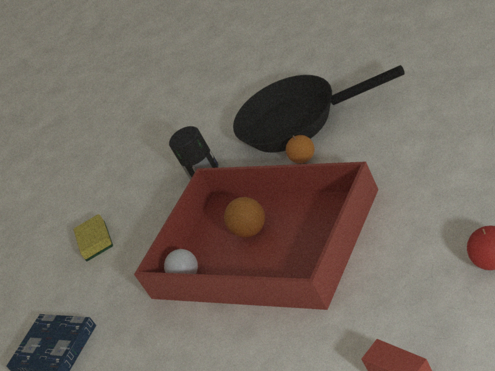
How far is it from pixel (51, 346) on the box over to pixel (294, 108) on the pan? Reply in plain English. Roughly 0.77 meters.
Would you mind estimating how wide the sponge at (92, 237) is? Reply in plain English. Around 0.07 meters, I'd say.
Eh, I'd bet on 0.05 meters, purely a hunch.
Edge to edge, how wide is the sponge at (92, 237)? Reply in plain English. Around 0.07 meters across.
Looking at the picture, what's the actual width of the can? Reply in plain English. Roughly 0.07 meters.
